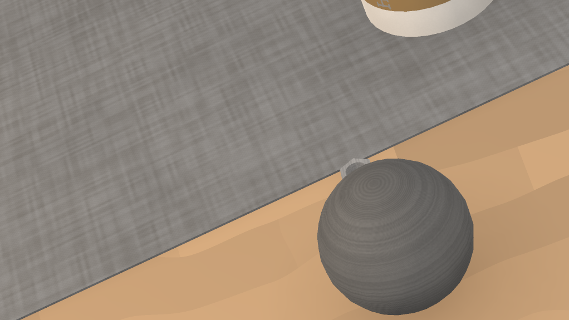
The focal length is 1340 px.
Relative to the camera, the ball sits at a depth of 45.6 centimeters.
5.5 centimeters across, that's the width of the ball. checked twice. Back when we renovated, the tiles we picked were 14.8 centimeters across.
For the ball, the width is 5.5 centimeters.
